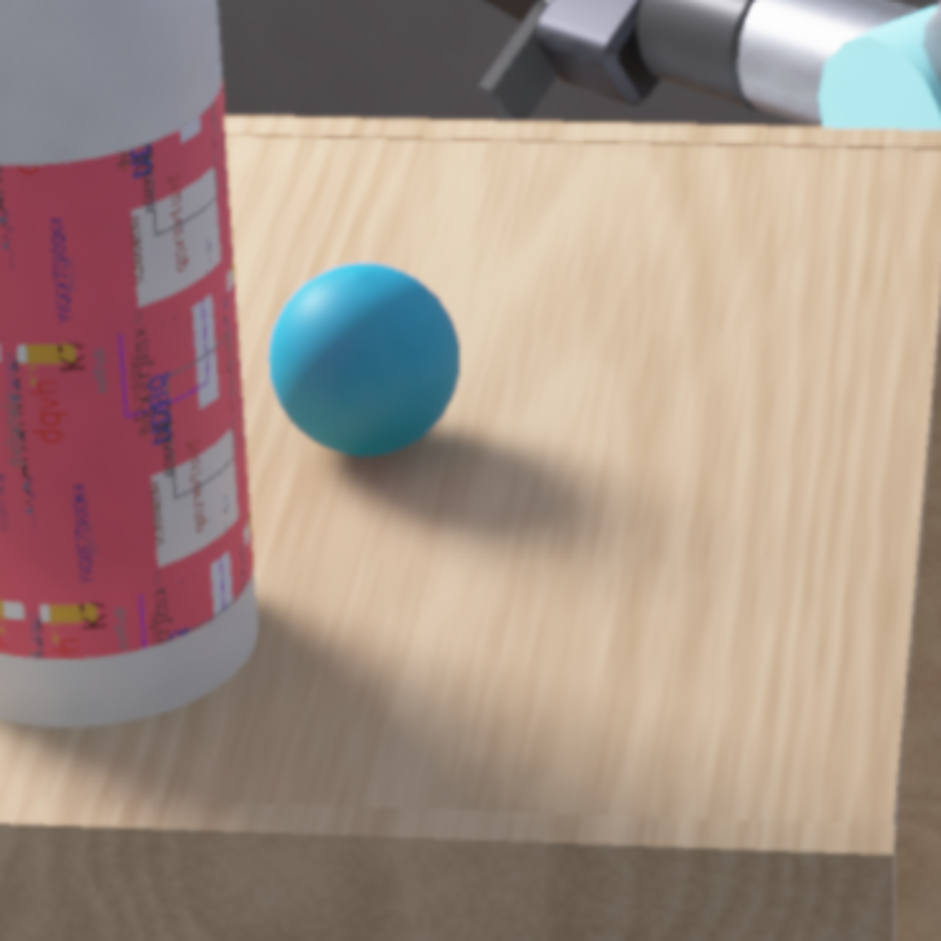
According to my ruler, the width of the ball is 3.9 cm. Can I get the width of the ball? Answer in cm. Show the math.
Physical size = 3.9 cm (from the question)
So the width is 3.9 cm.
